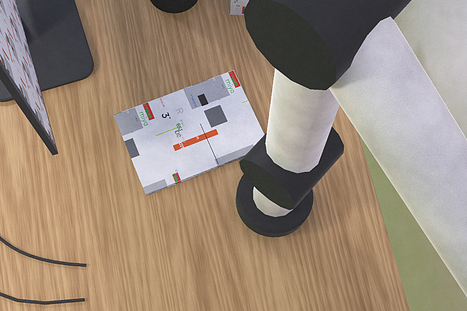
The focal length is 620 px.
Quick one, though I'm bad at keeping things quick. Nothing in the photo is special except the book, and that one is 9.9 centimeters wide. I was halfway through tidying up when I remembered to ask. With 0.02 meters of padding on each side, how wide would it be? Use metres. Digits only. 0.139
